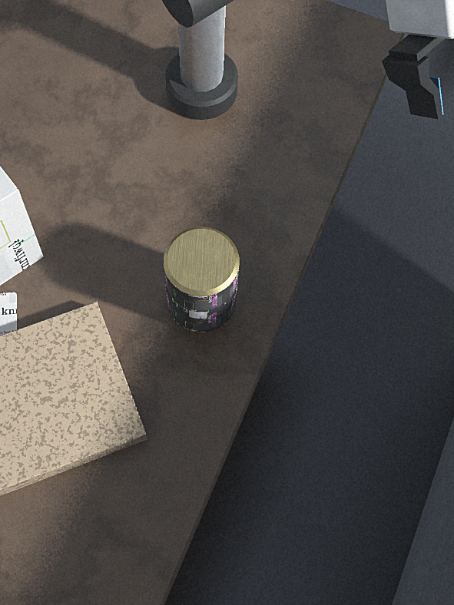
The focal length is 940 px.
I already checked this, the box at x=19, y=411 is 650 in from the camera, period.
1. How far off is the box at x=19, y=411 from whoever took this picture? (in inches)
About 37 in, going by the photo. Is 650 in a typo?
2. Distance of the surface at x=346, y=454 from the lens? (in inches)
66.6 in
